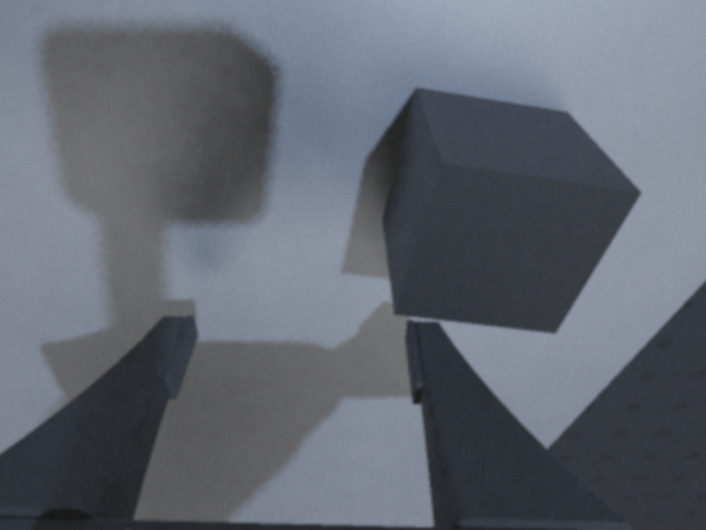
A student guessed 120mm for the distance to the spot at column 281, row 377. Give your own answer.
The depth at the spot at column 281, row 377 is 152mm.
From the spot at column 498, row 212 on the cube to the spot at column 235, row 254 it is 67mm.
